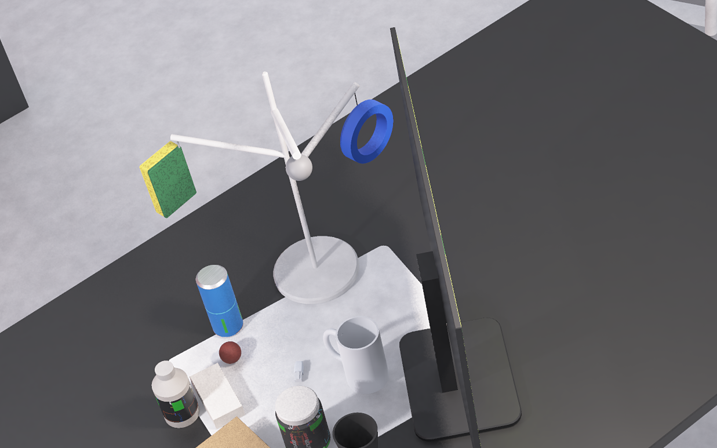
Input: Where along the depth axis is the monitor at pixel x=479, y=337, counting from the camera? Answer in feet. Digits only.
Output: 7.8
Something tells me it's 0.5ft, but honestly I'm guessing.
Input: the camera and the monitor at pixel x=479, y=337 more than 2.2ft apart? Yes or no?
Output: yes
